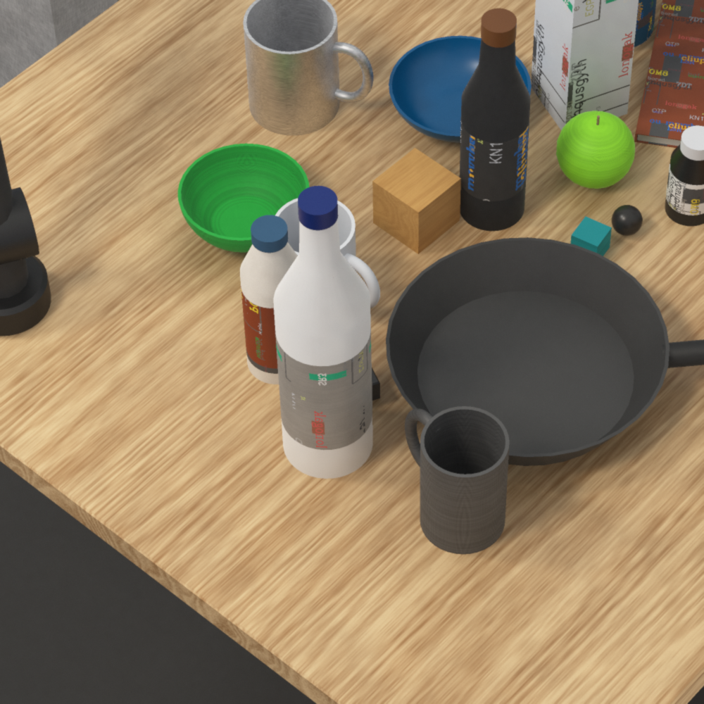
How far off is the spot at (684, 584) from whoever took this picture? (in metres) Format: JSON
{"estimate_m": 1.9}
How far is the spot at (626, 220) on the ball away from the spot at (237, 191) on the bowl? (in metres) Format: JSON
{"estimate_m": 0.4}
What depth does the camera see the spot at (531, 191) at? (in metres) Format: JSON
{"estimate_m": 2.2}
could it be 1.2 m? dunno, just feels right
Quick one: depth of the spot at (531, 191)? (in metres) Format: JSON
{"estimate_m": 2.2}
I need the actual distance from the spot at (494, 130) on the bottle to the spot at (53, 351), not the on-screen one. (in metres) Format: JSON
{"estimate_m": 0.4}
